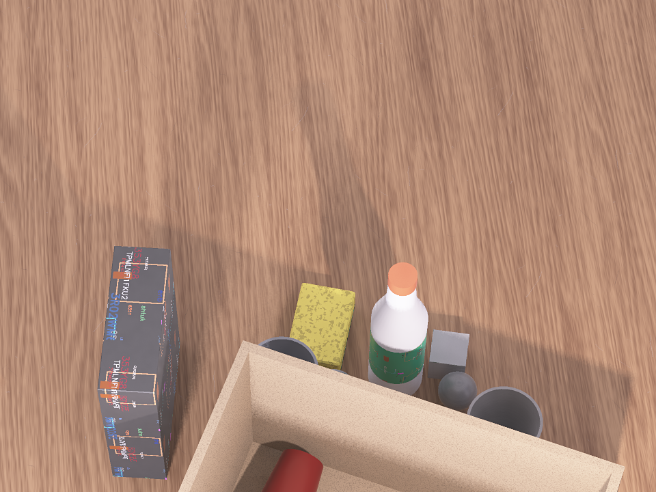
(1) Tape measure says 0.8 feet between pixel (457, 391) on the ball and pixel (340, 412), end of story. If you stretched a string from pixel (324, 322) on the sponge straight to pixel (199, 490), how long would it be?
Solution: 1.4 feet
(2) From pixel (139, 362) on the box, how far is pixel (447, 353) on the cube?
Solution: 1.6 feet
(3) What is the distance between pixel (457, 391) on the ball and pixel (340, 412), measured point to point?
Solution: 0.8 feet
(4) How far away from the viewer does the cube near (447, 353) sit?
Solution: 10.8 feet
